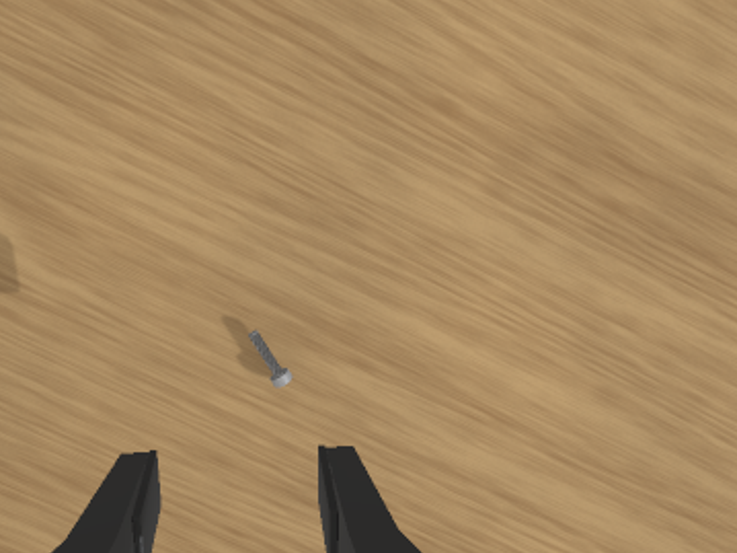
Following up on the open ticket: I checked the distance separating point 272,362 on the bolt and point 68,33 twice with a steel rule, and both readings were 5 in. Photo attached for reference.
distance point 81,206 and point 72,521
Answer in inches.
4.9 in
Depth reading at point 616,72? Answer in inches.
9.7 in
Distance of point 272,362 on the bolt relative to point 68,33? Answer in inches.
5 in
